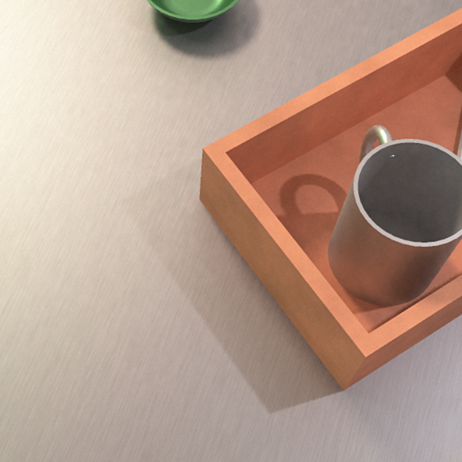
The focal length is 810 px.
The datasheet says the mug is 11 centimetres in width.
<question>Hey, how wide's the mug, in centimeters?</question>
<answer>11 cm</answer>
